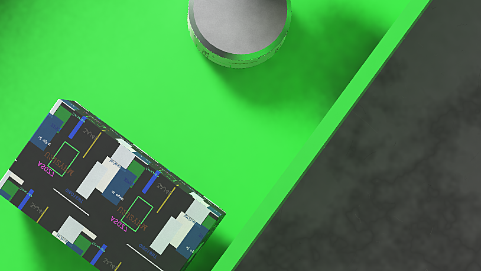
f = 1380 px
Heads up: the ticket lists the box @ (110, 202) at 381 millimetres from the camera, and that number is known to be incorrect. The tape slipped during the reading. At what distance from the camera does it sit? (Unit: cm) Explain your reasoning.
Physical size ≈ 15.5 cm
Edge pixels: (28, 142), (190, 262)
Size in the image = √((190 - 28)² + (262 - 142)²) = 202 px
Distance = focal length × physical size / size in the image = 1380 × 15.5 / 202 = 105.9 cm
